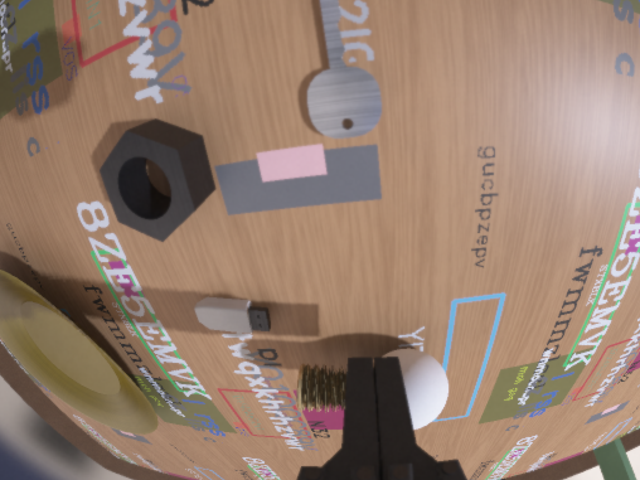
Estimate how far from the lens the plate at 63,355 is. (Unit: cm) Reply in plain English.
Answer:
The plate at 63,355 sits about 21.5 cm away.
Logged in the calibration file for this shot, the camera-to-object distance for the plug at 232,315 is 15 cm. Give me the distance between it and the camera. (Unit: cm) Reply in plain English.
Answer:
15 cm, as you mentioned.
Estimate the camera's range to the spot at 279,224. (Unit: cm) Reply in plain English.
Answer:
The depth is 13.1 cm.
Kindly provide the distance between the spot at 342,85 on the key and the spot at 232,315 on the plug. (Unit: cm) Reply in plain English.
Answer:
It comes to 11.3 cm.
